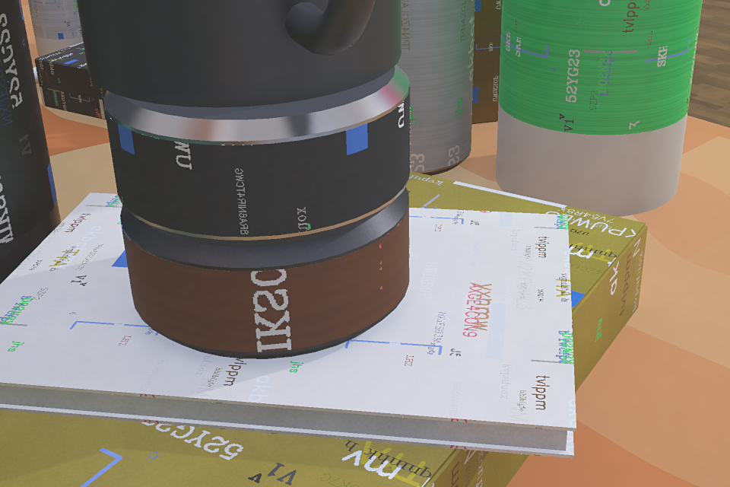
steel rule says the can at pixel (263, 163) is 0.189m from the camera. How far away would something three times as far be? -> 0.567m.
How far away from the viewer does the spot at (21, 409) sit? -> 0.21m.
